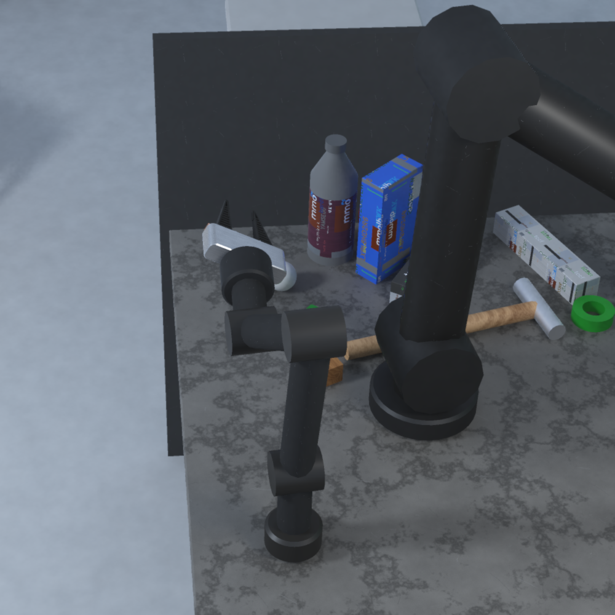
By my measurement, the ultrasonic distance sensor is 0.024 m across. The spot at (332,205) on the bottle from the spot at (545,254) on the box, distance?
approximately 0.32 m
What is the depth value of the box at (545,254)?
approximately 2.2 m
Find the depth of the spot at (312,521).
approximately 1.79 m
